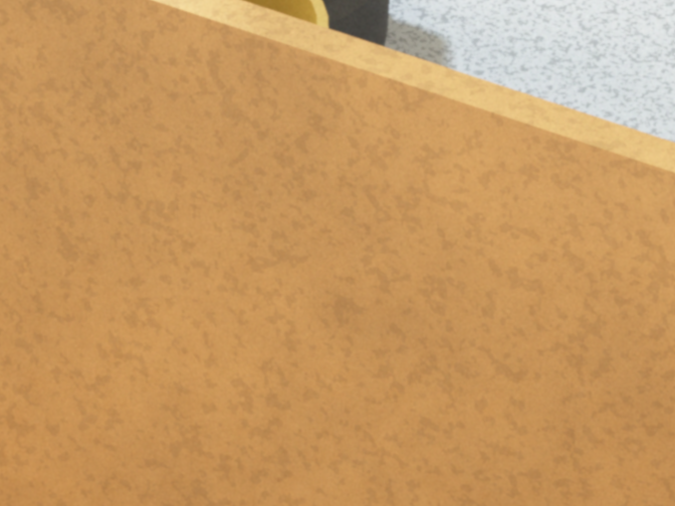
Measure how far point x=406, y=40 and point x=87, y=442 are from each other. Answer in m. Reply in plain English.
From point x=406, y=40 to point x=87, y=442 it is 0.3 m.
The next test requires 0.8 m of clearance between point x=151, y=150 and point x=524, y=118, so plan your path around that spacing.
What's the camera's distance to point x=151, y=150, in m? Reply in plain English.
Seen from the camera, point x=151, y=150 lies at a depth of 1.5 m.
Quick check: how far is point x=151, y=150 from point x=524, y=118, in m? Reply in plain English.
The 3D distance between point x=151, y=150 and point x=524, y=118 comes to 0.1 m.
